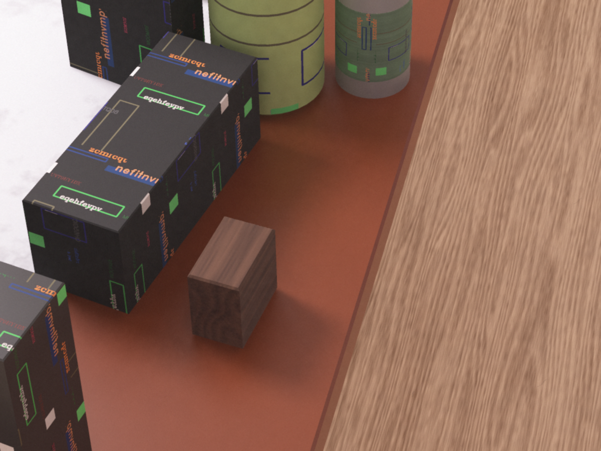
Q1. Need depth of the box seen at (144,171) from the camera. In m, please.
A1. Approx. 1.043 meters.

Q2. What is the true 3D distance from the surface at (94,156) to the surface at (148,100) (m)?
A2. Approx. 0.06 meters.

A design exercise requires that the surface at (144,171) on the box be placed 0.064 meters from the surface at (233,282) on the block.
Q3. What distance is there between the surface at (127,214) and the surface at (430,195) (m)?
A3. Approx. 1.321 meters.

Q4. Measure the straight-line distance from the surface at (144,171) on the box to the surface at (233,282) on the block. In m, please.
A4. Approx. 0.097 meters.

